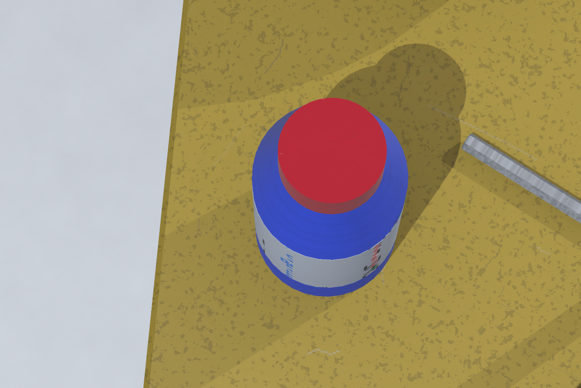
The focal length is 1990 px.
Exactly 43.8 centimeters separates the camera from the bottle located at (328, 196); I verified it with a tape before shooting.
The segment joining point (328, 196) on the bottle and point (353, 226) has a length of 1.8 centimeters.
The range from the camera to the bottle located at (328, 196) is 43.8 centimeters.
